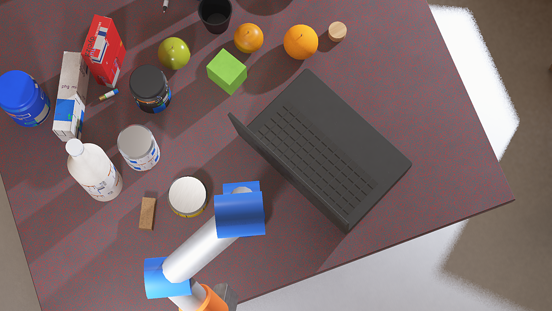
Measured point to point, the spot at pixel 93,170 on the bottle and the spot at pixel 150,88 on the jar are 0.8 ft apart.
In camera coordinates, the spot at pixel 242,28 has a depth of 6.2 ft.
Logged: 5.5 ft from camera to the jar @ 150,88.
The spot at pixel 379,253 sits 8 ft from the camera.
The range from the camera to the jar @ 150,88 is 5.5 ft.
